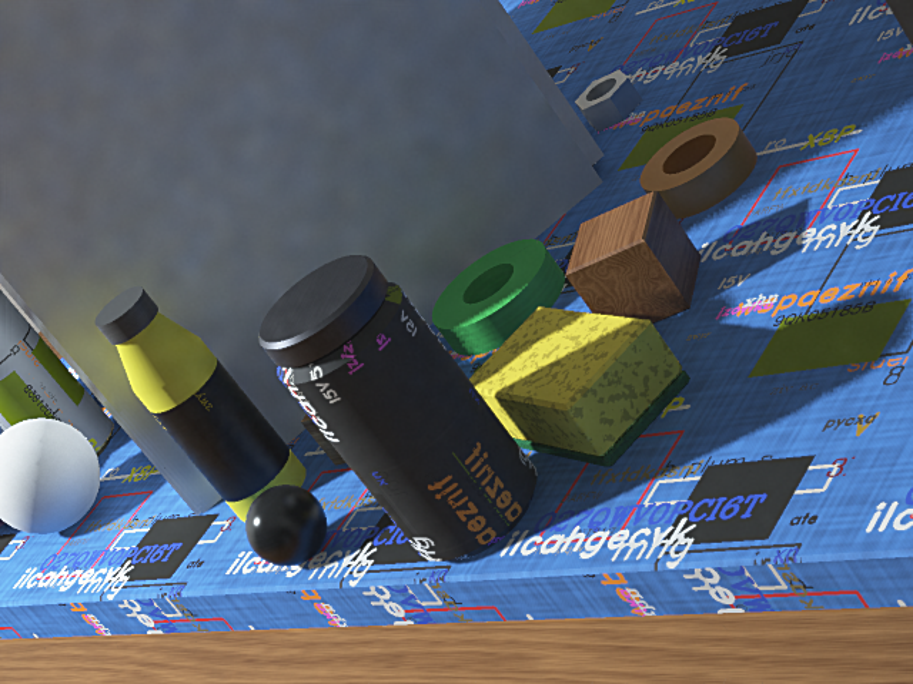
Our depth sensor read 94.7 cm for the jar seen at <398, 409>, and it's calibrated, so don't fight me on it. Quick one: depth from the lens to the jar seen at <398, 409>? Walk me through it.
Depth = 94.7 cm (from the question)
No estimate is needed, so the answer is 94.7 cm.
